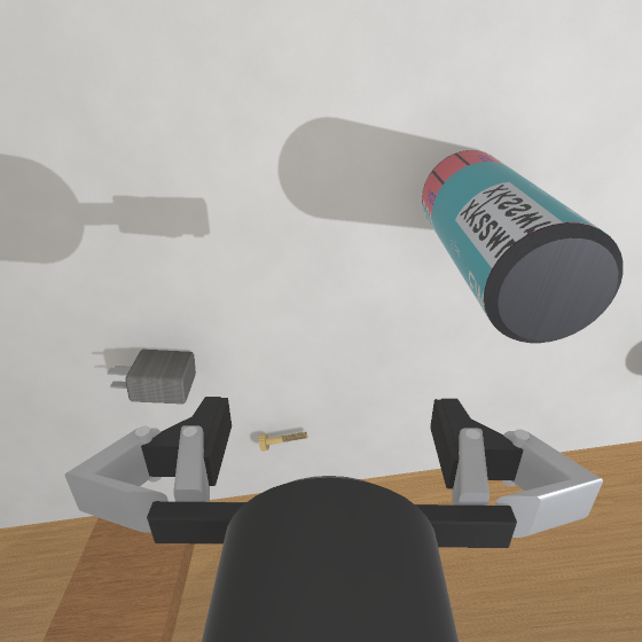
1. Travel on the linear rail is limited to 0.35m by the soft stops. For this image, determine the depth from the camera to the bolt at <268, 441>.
0.394m
